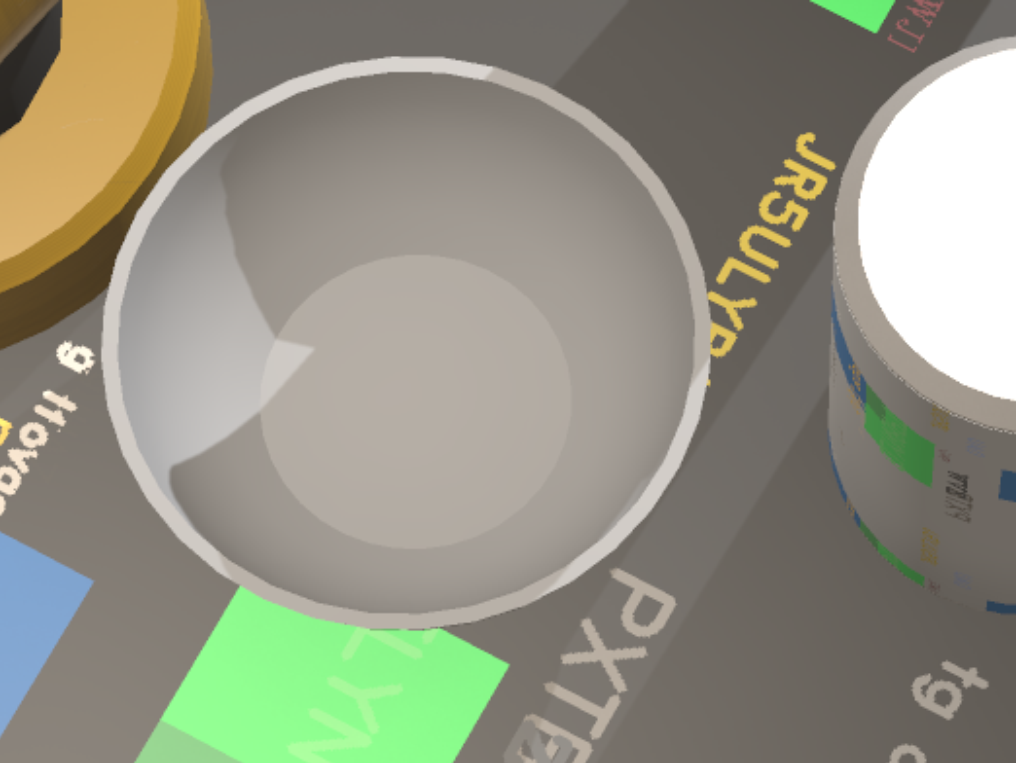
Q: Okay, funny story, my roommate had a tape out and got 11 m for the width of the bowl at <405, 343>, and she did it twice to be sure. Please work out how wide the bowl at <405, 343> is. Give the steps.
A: 11 m can't be right, so I'll go by the picture.
Depth: about 115.1 cm
Edges: (102, 343), (709, 343)
Size in the image = 709 - 102 = 607 px
Focal length: about 6280 px
Actual size = depth * size in the image / focal length = 115.1 * 607 / 6280 = 11.1 cm
